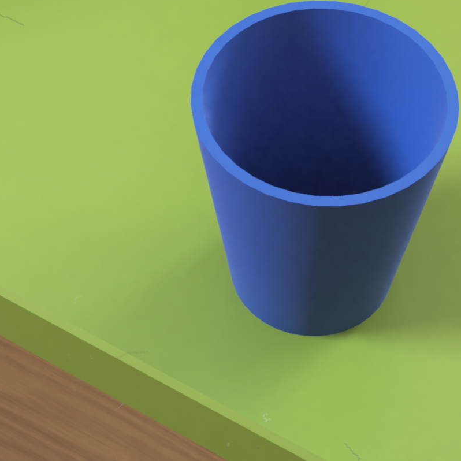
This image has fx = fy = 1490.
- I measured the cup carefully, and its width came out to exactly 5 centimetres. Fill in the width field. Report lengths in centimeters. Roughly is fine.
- 5 centimetres
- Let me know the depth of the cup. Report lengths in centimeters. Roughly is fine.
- roughly 33 centimetres
